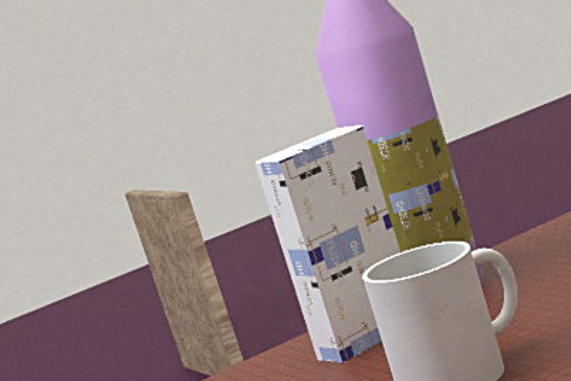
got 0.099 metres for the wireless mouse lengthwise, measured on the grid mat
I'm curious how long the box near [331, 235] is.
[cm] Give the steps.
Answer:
Distance ≈ 108.0 cm
Endpoints: (307, 141), (372, 345)
Span in the image = √((372 - 307)² + (345 - 141)²) = 214 px
Focal length ≈ 1340 px
Physical span = distance × span in the image / focal length = 108.0 × 214 / 1340 = 17.2 cm
